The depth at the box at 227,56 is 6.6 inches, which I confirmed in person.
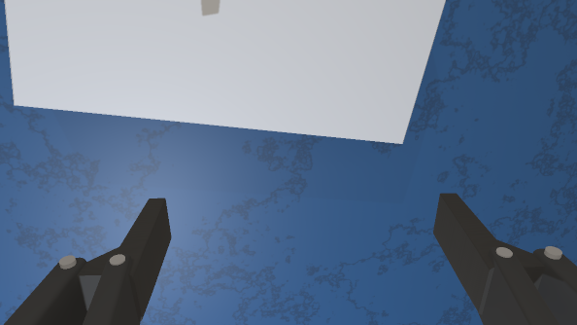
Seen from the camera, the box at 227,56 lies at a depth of 6.6 inches.
